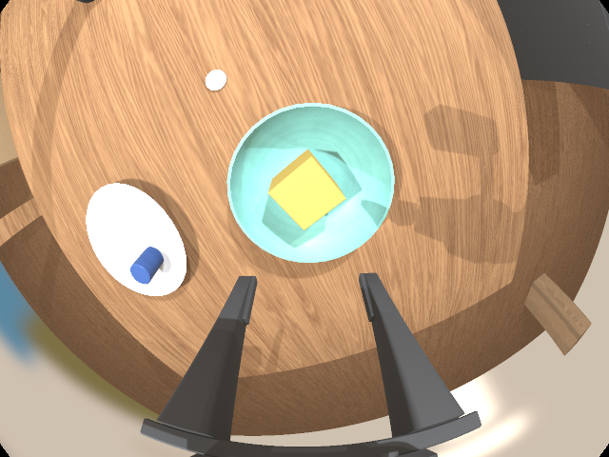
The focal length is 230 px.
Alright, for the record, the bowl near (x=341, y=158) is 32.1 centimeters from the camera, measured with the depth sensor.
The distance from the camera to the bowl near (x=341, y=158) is 32.1 centimeters.
